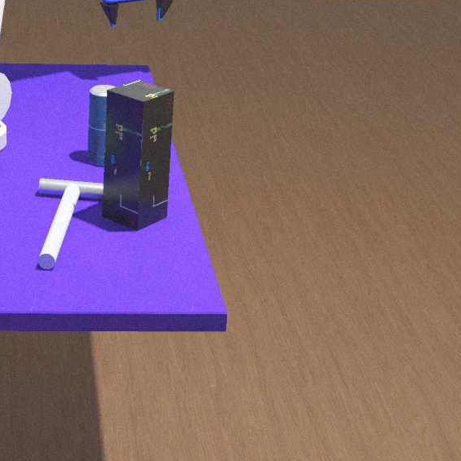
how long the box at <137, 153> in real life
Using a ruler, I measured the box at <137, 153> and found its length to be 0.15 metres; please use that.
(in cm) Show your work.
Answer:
True size ≈ 15.0 cm, as given
No estimate is needed, so the answer is 15.0 cm.
